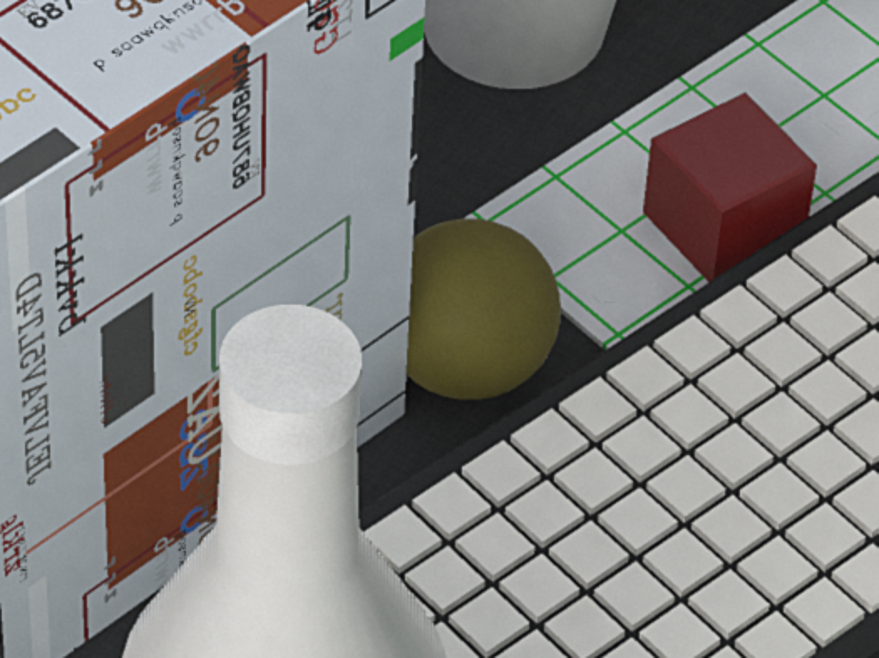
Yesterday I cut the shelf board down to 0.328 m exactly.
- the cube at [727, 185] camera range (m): 1.274
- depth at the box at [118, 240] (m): 1.095
